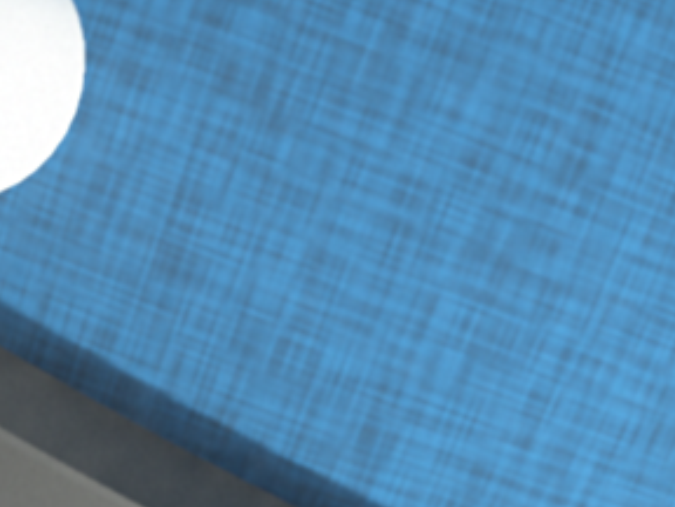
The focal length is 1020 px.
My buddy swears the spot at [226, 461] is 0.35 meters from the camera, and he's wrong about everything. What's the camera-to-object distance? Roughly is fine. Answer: Close to 0.32 meters.
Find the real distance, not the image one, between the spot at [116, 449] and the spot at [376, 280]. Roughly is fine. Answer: 0.09 meters
